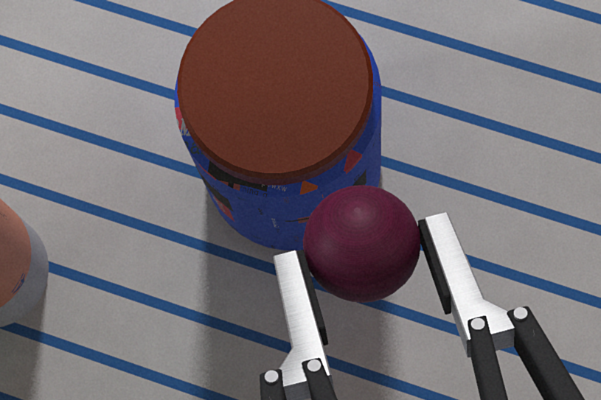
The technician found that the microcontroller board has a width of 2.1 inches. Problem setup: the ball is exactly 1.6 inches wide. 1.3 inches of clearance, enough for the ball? No
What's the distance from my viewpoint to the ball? The camera is 20.4 inches from the ball.
